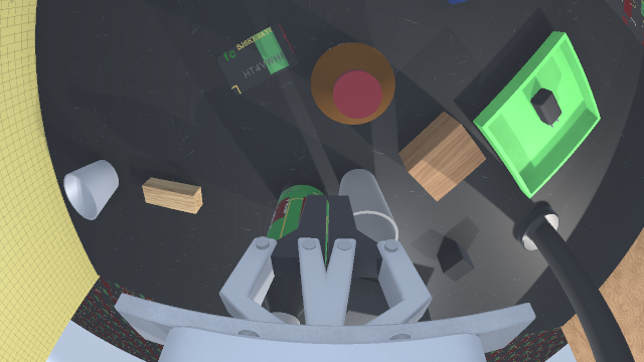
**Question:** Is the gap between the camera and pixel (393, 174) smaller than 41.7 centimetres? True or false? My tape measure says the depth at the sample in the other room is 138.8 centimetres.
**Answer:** True

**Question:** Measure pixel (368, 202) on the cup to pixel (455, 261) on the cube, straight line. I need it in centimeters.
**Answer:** Approximately 22.4 centimetres

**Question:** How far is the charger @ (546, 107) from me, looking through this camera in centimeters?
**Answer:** Approximately 24.4 centimetres

